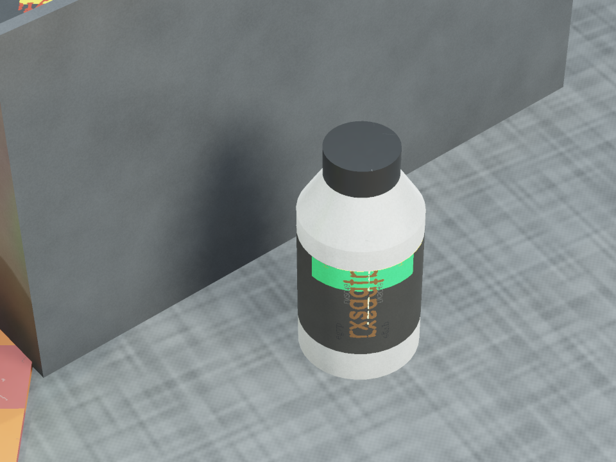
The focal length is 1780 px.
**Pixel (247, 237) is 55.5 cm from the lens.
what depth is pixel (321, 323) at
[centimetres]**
Approximately 51.5 cm

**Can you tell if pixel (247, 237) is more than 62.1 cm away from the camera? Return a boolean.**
False

